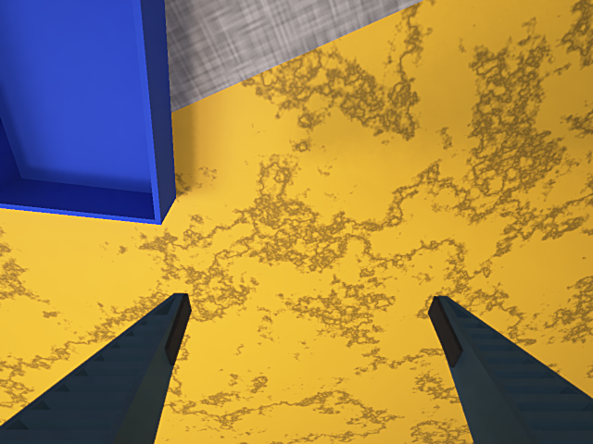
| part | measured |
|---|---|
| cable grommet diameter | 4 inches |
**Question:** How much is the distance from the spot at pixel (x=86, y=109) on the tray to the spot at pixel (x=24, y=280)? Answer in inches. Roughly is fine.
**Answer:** 6 inches

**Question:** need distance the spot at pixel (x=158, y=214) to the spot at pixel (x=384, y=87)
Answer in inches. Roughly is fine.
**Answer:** 6 inches

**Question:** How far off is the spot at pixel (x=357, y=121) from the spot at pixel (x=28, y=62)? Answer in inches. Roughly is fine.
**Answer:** 7 inches

